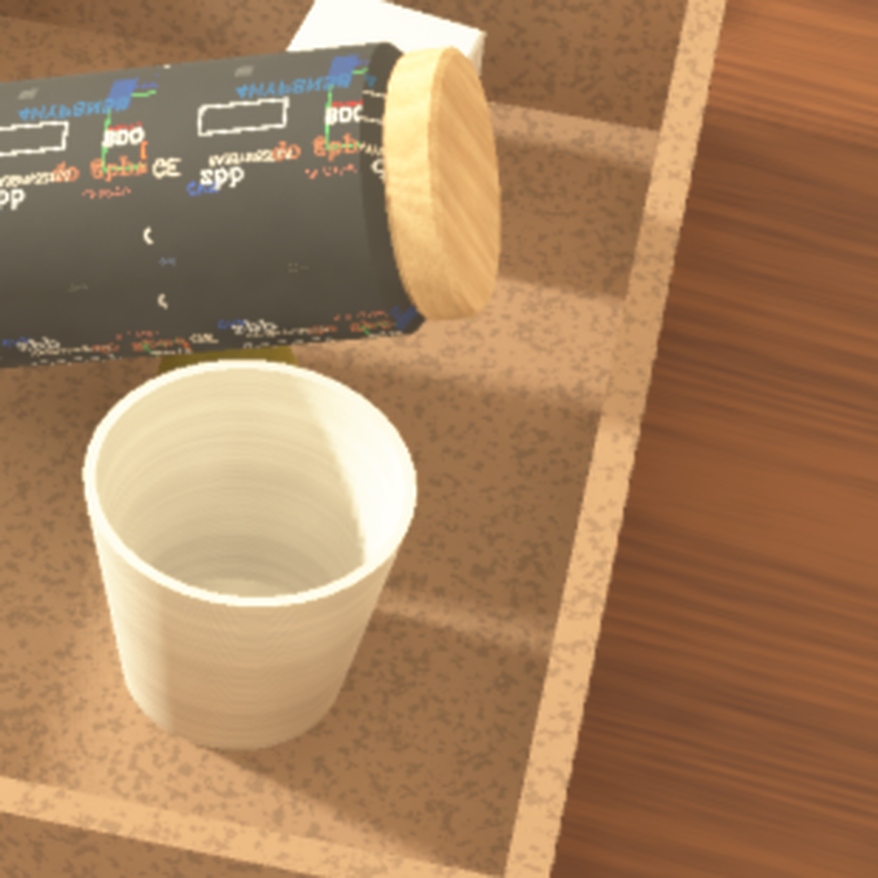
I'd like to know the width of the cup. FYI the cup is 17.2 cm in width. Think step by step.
Actual size ~ 17.2 cm (given)
Answer: 17.2 cm
